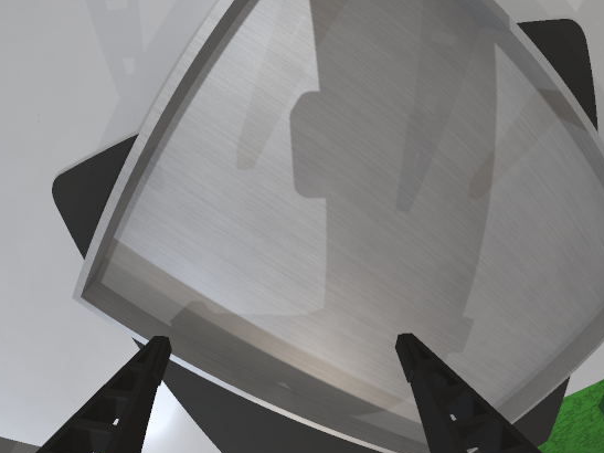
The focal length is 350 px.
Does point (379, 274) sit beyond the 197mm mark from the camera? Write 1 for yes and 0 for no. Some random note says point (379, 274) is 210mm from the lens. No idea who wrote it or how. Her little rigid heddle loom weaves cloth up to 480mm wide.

0

